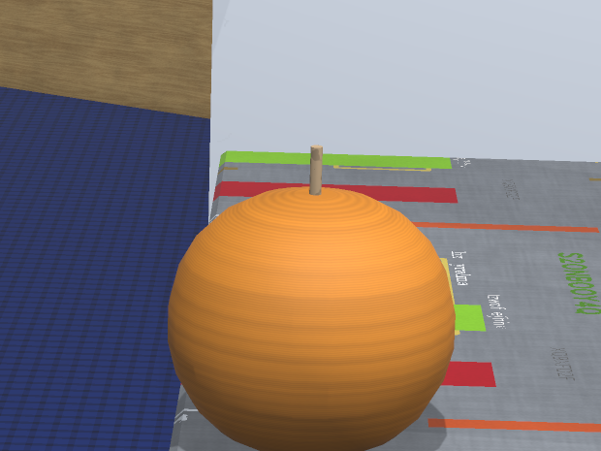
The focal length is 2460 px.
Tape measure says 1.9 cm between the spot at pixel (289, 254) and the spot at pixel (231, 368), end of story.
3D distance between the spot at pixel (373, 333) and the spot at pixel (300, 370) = 1.2 cm
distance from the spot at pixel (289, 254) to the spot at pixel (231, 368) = 1.9 cm
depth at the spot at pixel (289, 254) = 36.4 cm
